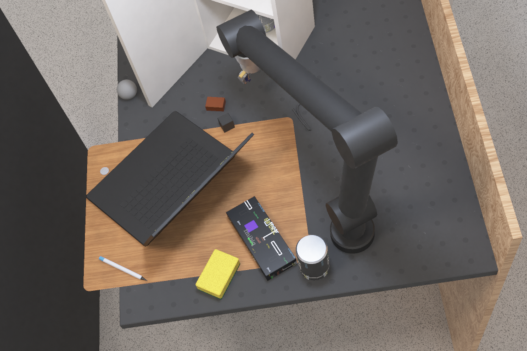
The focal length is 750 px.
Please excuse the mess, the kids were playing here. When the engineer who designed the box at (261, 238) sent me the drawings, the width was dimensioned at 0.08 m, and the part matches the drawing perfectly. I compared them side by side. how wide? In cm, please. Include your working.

Actual size = 8.0 cm, as given
No estimate is needed, so the answer is 8.0 cm.
